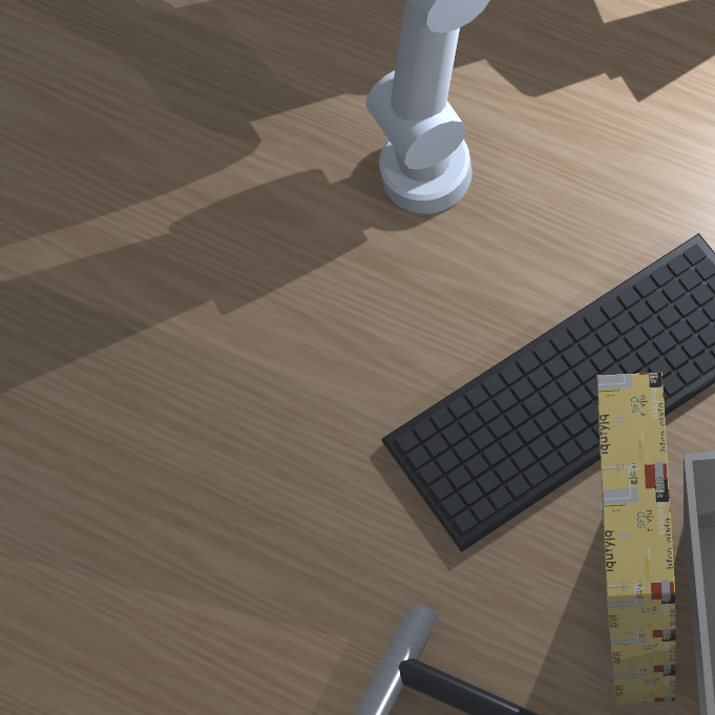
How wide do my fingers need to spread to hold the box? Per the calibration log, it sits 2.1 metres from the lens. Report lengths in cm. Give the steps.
Depth = 210.0 cm (your figure)
Edge pixels: (603, 540), (670, 536)
Apparent size = √((670 − 603)² + (540 − 536)²) = 67 px
Focal length ≈ 2390 px
Actual size = depth × apparent size / focal length = 210.0 × 67 / 2390 = 5.9 cm
